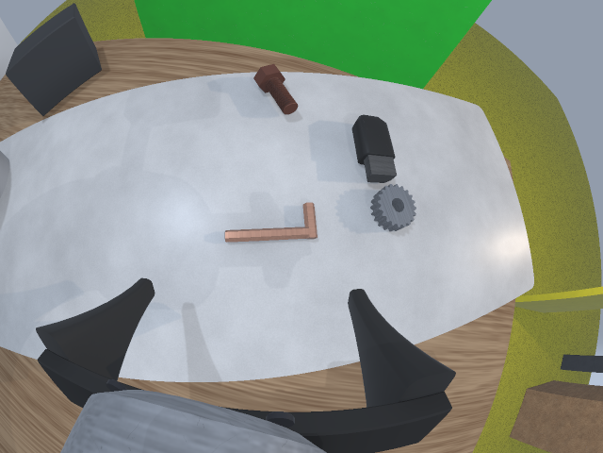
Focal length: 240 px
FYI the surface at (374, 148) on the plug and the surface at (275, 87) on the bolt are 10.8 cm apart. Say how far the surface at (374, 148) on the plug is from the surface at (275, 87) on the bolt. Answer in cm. 10.8 cm
